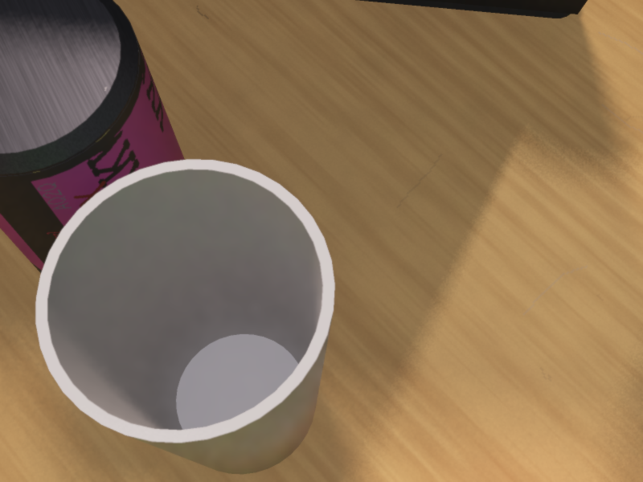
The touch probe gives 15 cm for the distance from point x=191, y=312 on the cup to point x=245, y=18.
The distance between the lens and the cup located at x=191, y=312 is 31.9 cm.
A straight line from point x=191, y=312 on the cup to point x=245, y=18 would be 15 cm long.
